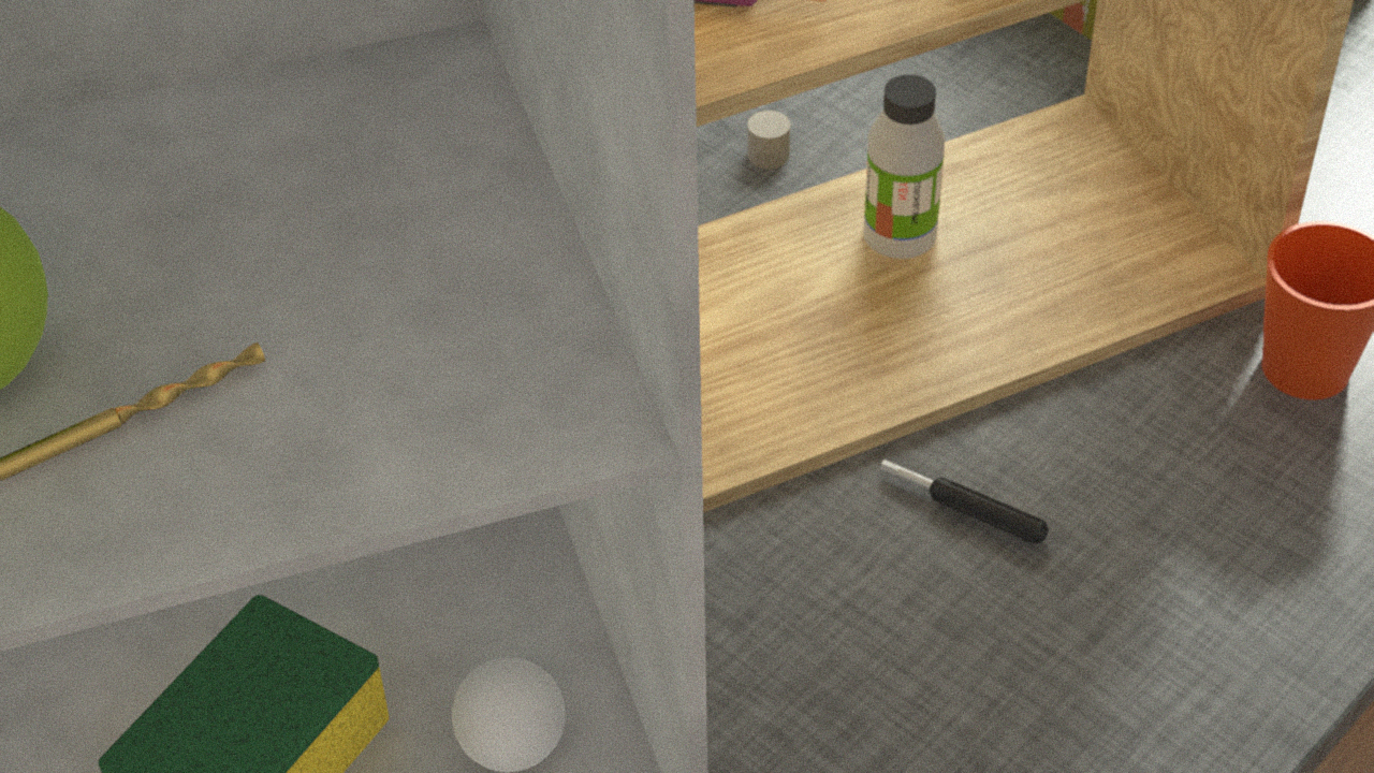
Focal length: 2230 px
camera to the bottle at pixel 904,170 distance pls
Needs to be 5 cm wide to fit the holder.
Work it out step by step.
Real size ≈ 4.3 cm
Endpoints: (867, 163), (941, 169)
Size in pixels = √((941 - 867)² + (169 - 163)²) = 74 px
Distance = focal length · real size / size in pixels = 2230 · 4.3 / 74 = 129.6 cm
